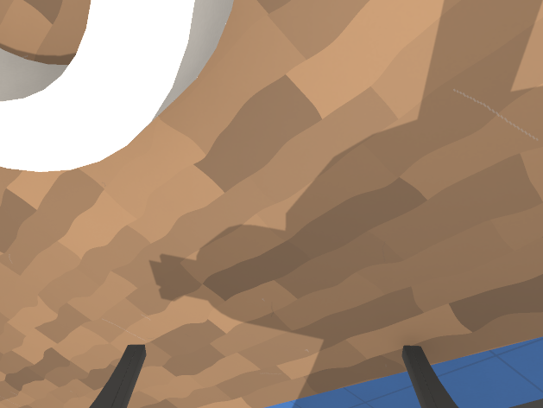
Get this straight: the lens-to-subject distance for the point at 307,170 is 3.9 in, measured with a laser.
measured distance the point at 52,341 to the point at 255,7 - 6.8 in
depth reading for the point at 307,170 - 3.9 in
